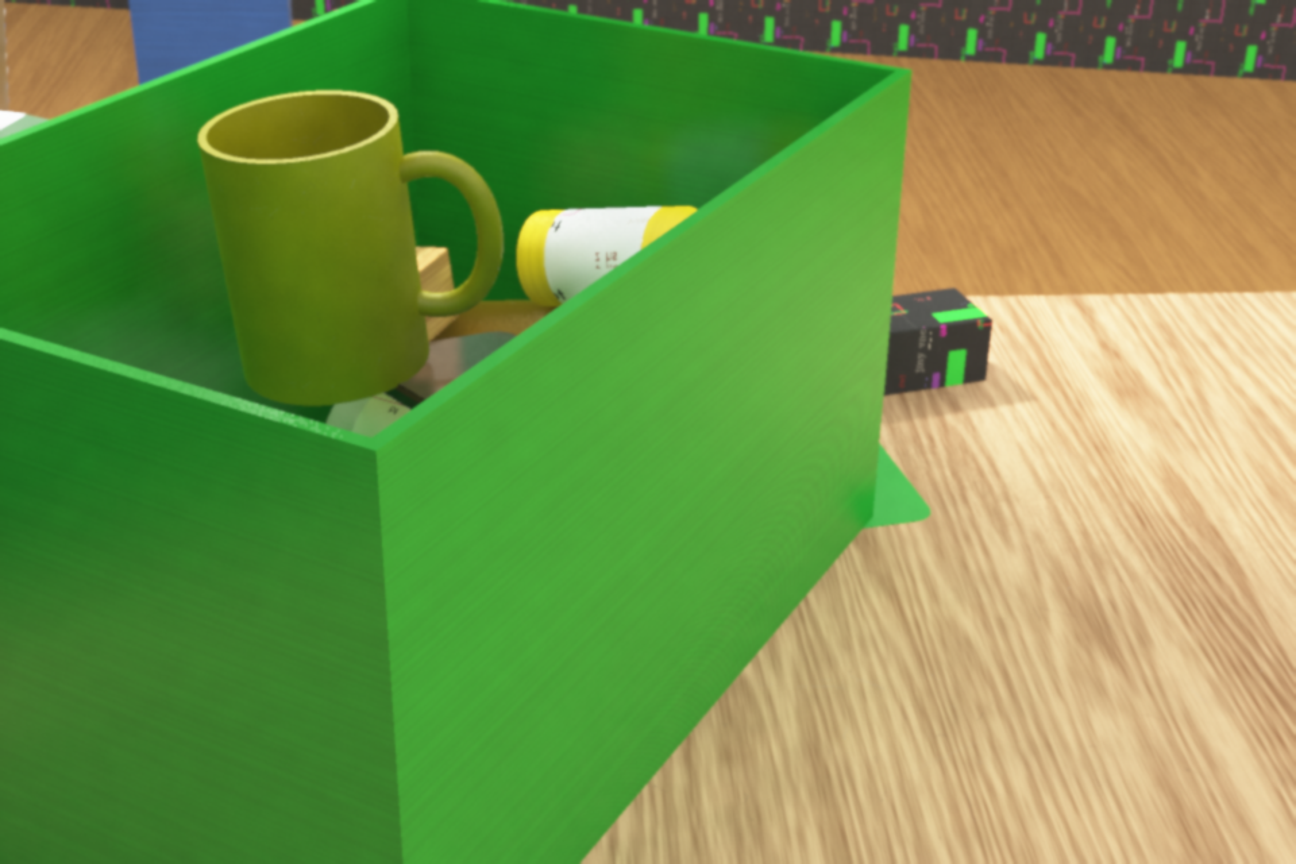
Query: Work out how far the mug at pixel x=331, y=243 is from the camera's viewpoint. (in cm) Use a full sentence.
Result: The z-distance from the camera to the mug at pixel x=331, y=243 is 68.8 cm.
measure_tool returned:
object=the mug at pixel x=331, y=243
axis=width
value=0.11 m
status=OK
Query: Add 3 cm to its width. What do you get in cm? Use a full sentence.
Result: It works out to 14 cm.
